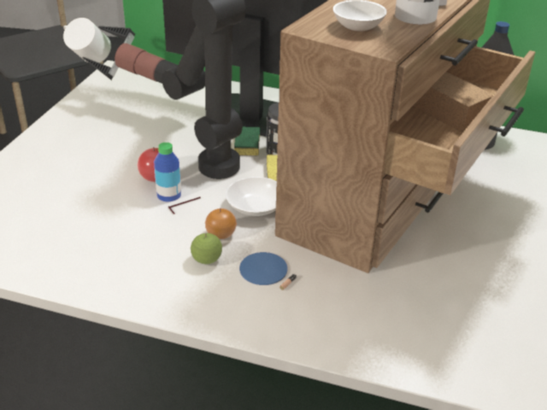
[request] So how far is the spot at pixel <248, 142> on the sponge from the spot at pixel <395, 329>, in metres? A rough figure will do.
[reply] 0.7
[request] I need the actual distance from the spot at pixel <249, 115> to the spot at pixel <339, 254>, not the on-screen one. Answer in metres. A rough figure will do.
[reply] 0.6
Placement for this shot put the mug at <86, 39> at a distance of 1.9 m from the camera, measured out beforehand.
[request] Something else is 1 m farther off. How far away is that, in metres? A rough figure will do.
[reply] 2.9
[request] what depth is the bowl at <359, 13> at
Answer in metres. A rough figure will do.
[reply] 1.4
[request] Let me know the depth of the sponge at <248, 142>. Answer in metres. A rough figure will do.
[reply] 1.8
